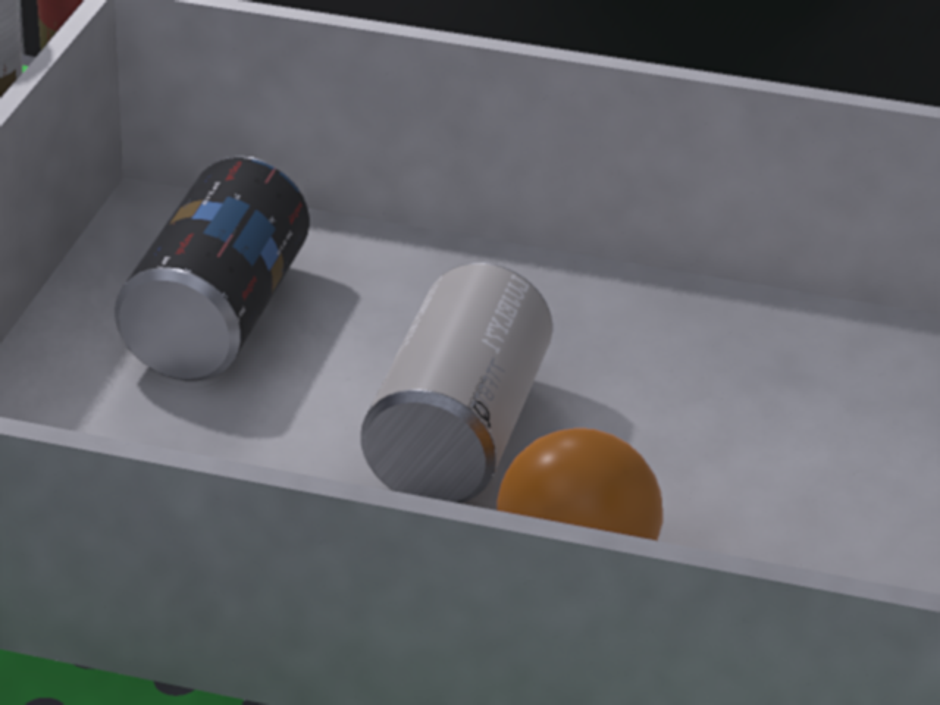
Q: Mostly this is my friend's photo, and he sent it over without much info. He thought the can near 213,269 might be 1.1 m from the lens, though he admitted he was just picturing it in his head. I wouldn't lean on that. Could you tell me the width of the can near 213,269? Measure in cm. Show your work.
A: Distance from the camera ≈ 133.1 cm
Opposite edges: (160, 232), (266, 303)
Size in the image = sqrt((266 - 160)^2 + (303 - 232)^2) = 128 px
Focal length ≈ 2640 px
Physical size = distance from the camera * size in the image / focal length = 133.1 * 128 / 2640 = 6.5 cm
